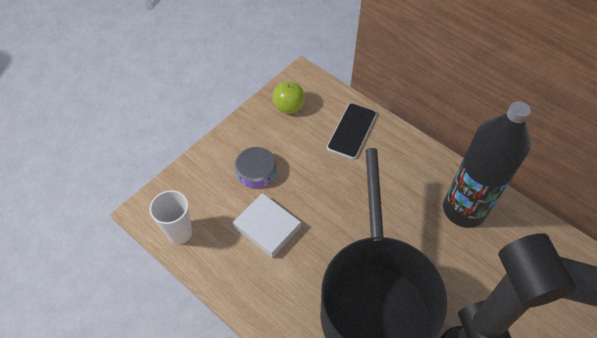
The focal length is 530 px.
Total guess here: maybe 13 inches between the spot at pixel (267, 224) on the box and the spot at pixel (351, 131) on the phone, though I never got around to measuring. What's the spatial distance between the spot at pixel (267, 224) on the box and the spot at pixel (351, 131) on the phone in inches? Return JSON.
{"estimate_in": 11.6}
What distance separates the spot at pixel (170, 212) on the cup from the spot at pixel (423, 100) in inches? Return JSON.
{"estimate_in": 32.3}
